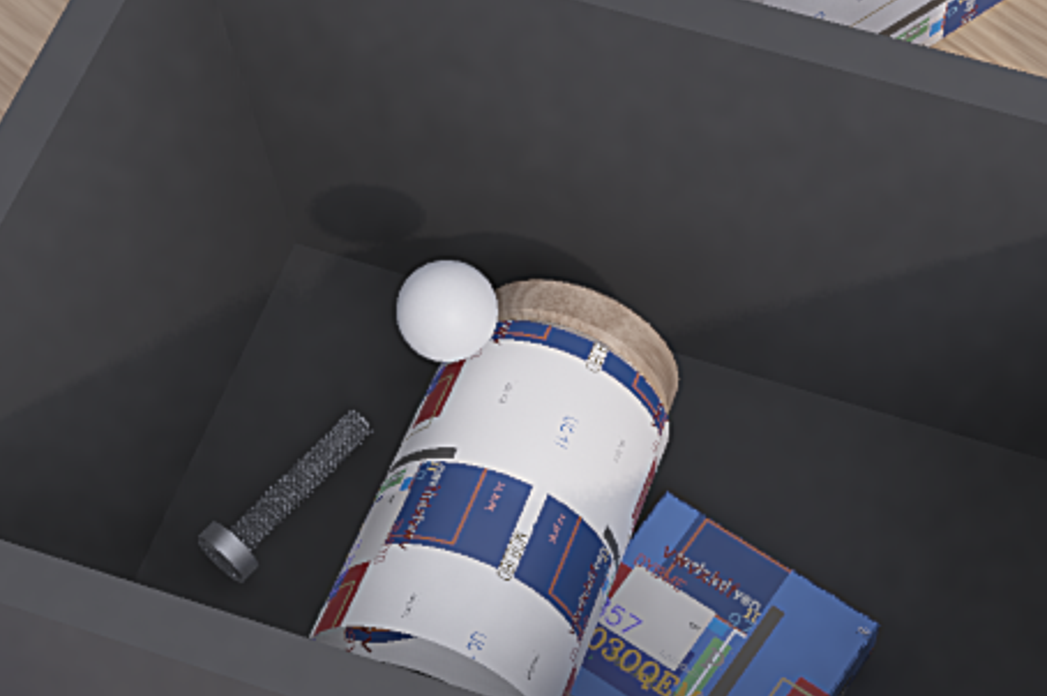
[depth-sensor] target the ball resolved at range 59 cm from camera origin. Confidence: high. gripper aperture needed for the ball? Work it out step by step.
Distance = 59.0 cm (as stated)
Edges: (397, 311), (496, 311)
Size in the image = 496 - 397 = 99 px
Focal length ≈ 1990 px
Physical size = distance · size in the image / focal length = 59.0 · 99 / 1990 = 2.9 cm
